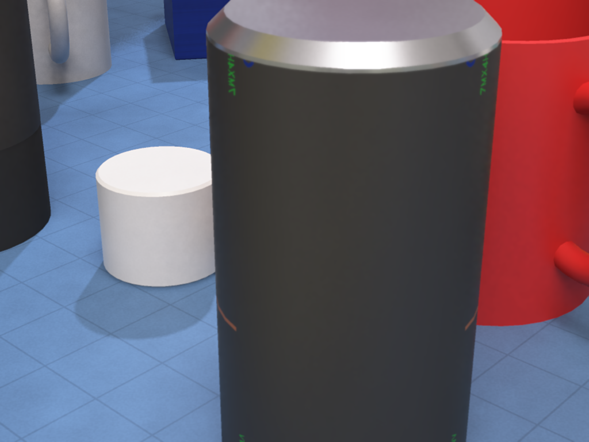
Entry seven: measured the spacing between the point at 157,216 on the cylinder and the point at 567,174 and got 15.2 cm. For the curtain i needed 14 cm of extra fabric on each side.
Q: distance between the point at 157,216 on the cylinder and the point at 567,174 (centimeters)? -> 15.2 cm
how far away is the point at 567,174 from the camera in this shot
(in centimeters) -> About 35 cm
